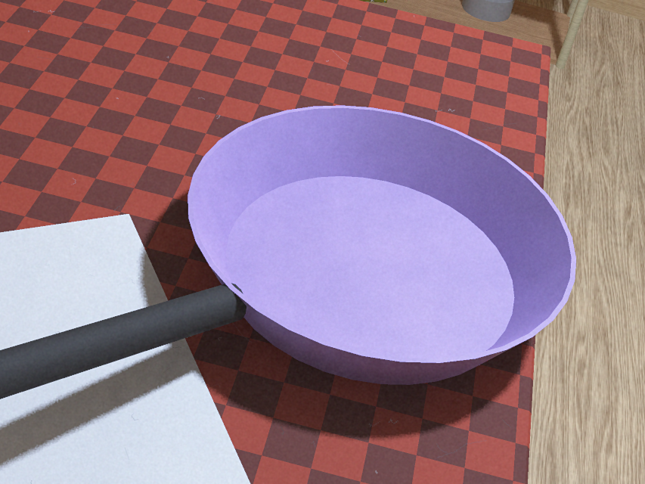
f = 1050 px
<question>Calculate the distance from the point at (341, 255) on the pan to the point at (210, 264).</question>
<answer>4.5 in.</answer>
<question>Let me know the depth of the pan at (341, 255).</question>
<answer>26.5 in.</answer>
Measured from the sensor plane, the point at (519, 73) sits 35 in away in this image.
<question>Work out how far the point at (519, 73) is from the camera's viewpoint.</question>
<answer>35 in.</answer>
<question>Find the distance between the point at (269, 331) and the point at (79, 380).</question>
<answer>4.1 in.</answer>
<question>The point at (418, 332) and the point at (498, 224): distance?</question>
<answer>4.6 in.</answer>
